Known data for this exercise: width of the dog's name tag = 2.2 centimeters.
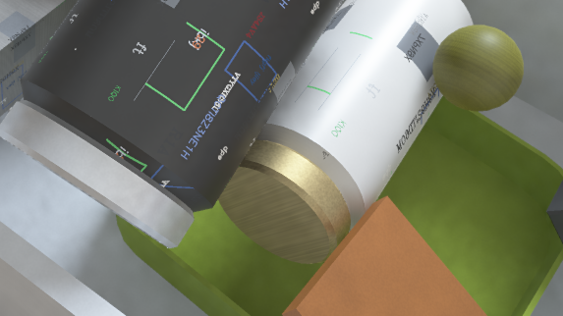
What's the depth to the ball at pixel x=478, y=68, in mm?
about 317 mm
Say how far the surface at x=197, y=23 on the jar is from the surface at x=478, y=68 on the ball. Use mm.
about 122 mm
